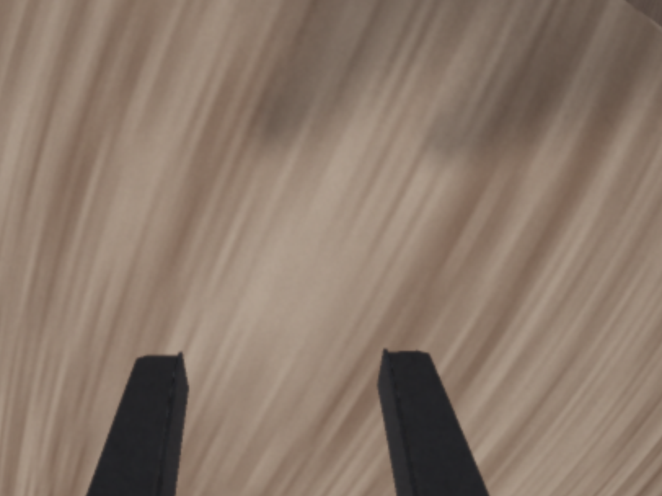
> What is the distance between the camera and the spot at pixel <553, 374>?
Approx. 15 cm.
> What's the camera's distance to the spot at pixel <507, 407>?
Approx. 15 cm.
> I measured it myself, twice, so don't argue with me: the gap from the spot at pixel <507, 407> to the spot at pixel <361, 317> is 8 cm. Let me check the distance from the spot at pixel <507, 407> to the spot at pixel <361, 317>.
8 cm.
